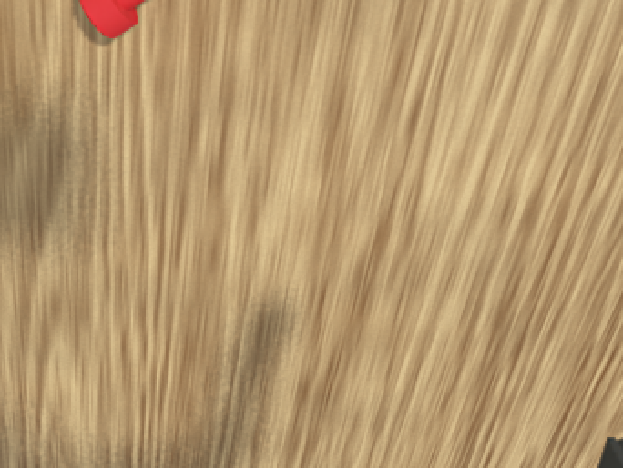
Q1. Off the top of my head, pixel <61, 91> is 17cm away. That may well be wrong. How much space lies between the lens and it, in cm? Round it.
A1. 21

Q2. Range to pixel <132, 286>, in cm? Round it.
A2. 25

